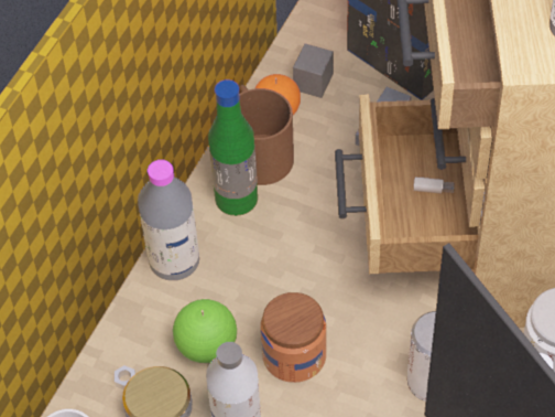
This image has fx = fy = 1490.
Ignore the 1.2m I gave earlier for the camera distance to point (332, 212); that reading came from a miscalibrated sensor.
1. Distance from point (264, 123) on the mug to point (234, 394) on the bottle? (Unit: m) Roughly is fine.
0.5
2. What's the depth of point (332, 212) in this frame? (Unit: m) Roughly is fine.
2.1
